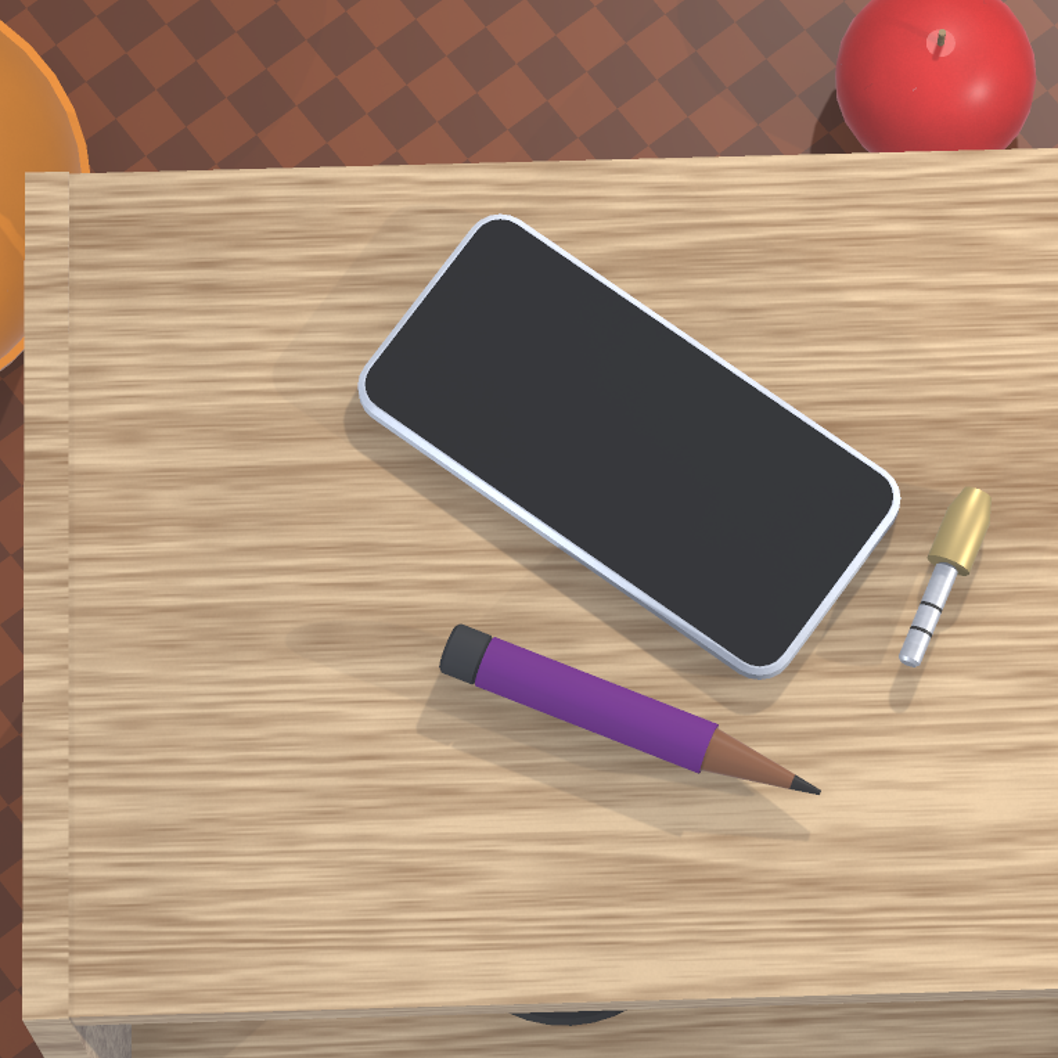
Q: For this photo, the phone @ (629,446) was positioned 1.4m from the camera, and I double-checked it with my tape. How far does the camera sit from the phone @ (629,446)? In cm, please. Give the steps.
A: Distance = 140.0 cm (as stated)
No estimate is needed, so the answer is 140.0 cm.
